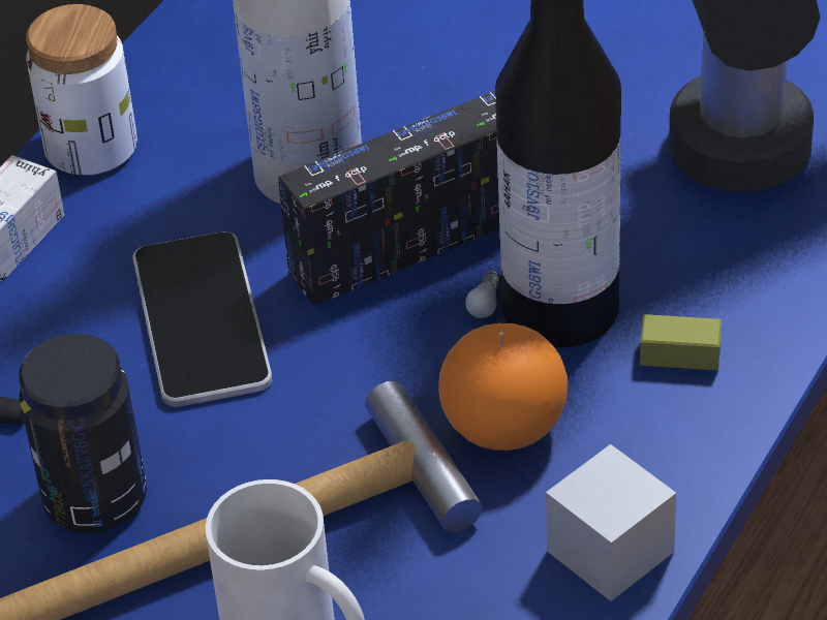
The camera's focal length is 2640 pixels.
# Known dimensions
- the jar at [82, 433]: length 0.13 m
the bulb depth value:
1.77 m
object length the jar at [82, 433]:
0.13 m
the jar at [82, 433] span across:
0.07 m
